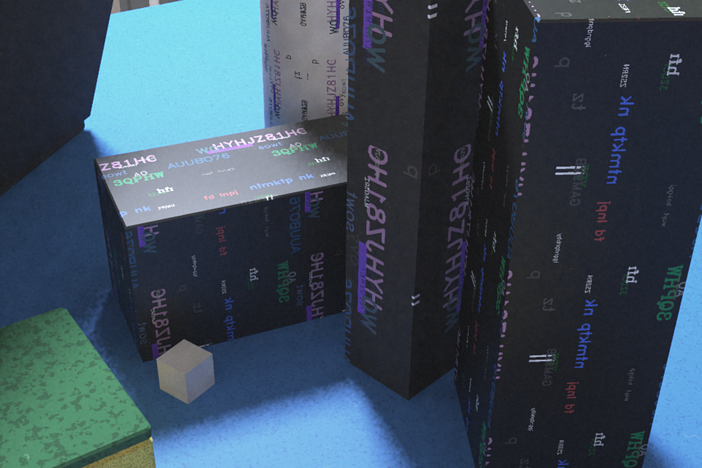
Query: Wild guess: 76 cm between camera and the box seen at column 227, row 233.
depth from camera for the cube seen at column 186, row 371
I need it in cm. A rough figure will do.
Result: 43 cm
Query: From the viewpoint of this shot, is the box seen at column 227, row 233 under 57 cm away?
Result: yes
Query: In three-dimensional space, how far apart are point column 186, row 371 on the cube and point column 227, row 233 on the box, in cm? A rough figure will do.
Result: 6 cm
